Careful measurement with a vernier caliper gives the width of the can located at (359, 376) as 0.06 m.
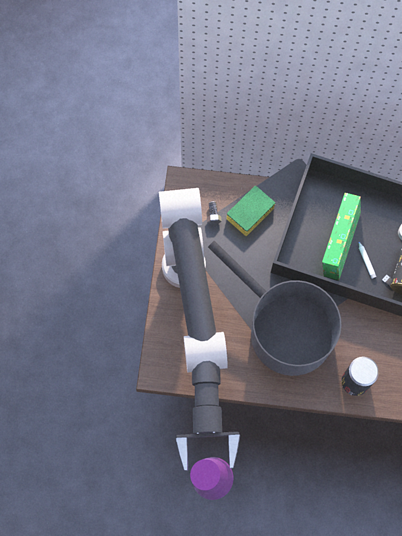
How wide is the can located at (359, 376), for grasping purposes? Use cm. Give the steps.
Actual span = 6.0 cm (your figure)
So the width is 6.0 cm.
